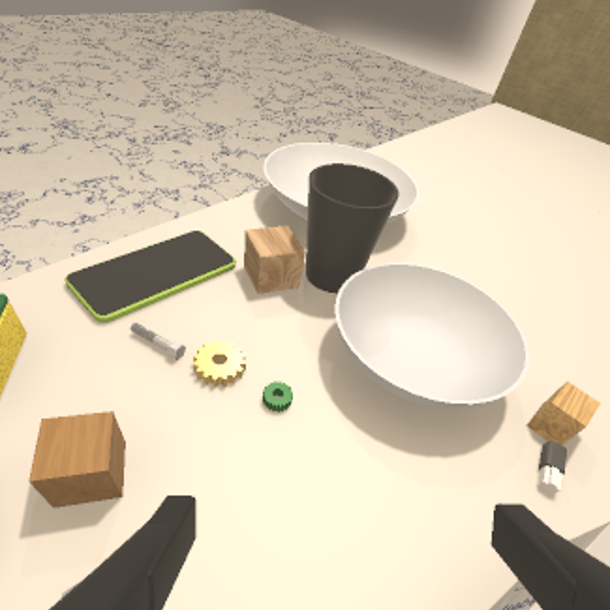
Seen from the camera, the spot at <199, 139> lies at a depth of 244 centimetres.
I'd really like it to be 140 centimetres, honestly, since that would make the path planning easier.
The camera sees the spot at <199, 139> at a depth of 244 centimetres.
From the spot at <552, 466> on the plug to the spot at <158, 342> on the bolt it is 30.5 centimetres.
